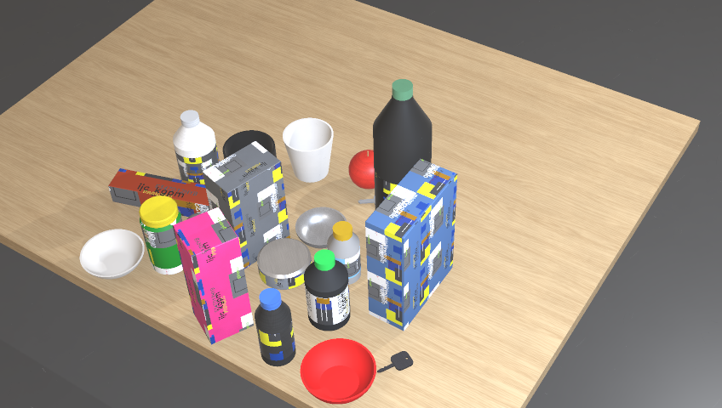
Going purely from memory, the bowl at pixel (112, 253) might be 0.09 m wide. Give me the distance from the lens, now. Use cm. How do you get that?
Actual span ≈ 9.9 cm
Endpoints: (80, 254), (143, 254)
Span in pixels = 143 − 80 = 63 px
Focal length ≈ 1010 px
Distance = focal length × actual span ÷ span in pixels = 1010 × 9.9 ÷ 63 = 158.7 cm
